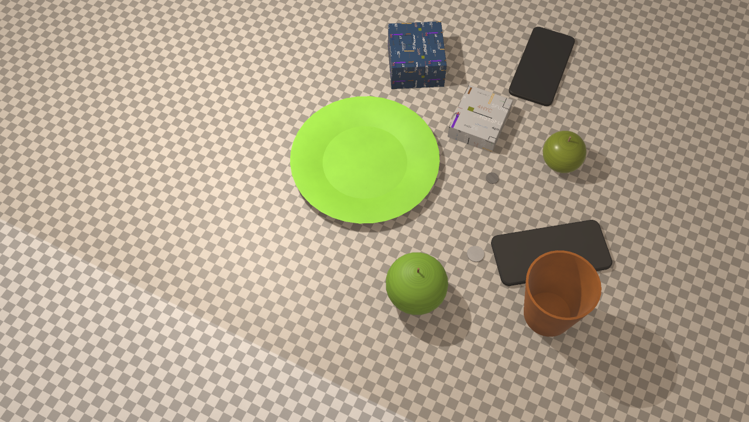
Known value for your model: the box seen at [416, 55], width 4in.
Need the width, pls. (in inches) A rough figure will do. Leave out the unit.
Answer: 4
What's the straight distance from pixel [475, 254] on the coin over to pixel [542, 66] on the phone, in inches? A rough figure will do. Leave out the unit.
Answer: 16
